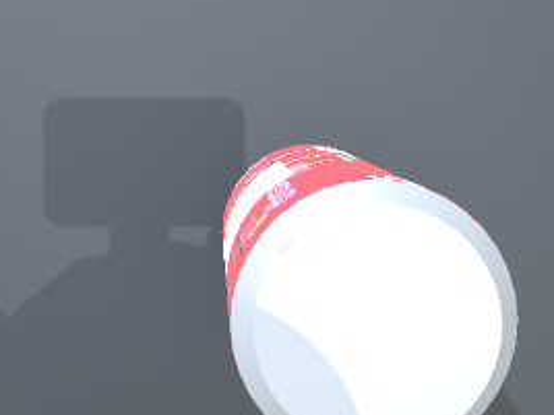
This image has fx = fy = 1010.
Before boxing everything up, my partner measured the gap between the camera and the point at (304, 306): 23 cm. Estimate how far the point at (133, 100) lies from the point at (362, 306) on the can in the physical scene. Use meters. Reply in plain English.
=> Straight-line distance, the point at (362, 306) on the can to the point at (133, 100): 0.186 metres.
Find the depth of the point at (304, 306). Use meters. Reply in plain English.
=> The camera is separated from the point at (304, 306) by 0.23 metres.
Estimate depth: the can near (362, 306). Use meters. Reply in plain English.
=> The can near (362, 306) sits 0.231 metres from the camera.
